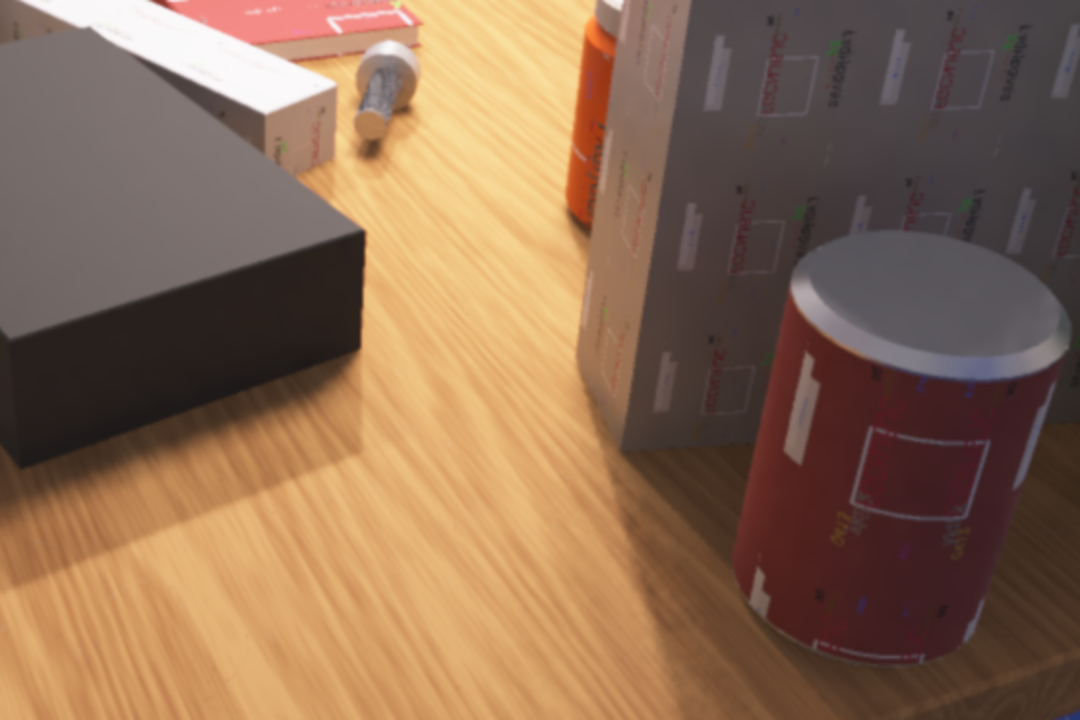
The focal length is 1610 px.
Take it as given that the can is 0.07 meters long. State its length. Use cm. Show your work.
Physical span = 7.0 cm (given)
No estimate is needed, so the answer is 7.0 cm.
